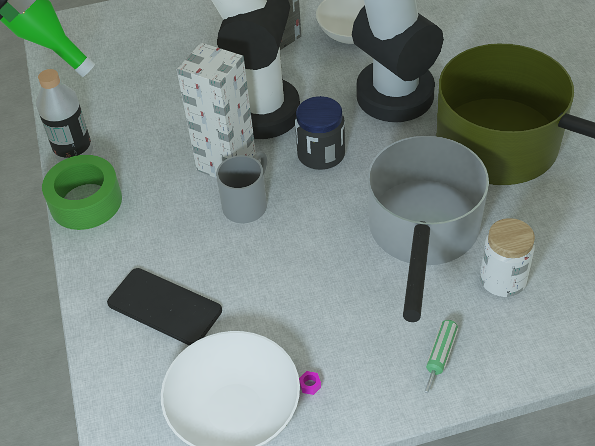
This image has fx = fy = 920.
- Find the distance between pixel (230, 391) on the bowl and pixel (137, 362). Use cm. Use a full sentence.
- Between pixel (230, 391) on the bowl and pixel (137, 362), the distance is 13.8cm.
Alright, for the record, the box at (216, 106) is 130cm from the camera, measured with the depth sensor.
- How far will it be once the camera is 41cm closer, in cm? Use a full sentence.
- Going by the figure you gave, it's 89cm.
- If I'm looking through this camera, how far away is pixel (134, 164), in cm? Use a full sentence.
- Pixel (134, 164) has a depth from the camera of 145.8cm.
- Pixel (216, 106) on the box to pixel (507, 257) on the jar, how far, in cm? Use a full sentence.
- Measured point to point, pixel (216, 106) on the box and pixel (507, 257) on the jar are 45.2cm apart.
